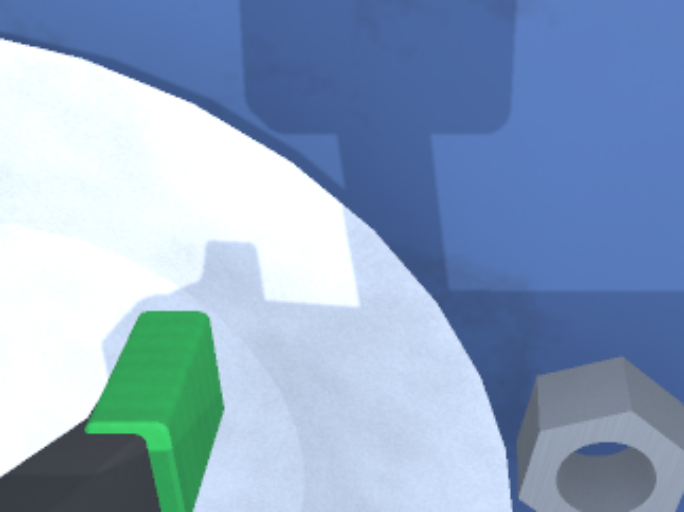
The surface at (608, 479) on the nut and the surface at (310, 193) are 0.096 metres apart.
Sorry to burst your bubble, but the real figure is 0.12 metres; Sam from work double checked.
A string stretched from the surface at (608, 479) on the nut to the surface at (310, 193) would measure 0.12 metres.
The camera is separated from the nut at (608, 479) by 0.264 metres.
